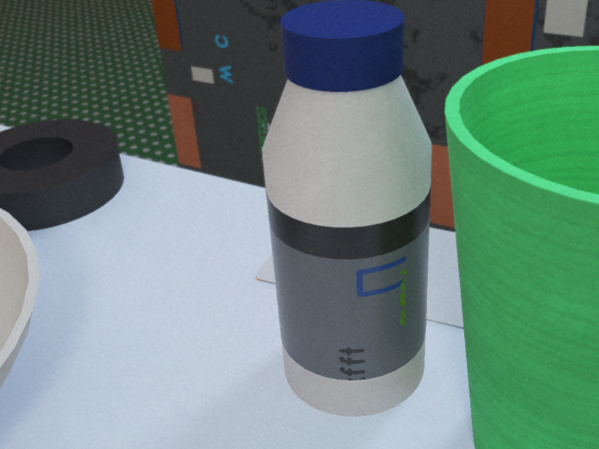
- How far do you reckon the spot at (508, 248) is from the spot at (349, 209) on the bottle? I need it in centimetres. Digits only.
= 4.8
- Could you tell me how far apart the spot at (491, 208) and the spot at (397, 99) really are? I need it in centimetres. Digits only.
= 4.8
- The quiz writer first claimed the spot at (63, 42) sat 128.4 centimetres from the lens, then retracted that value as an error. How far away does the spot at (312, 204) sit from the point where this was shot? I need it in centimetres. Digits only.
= 17.8
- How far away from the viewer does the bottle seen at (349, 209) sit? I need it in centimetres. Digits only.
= 17.6
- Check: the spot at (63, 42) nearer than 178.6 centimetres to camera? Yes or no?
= no
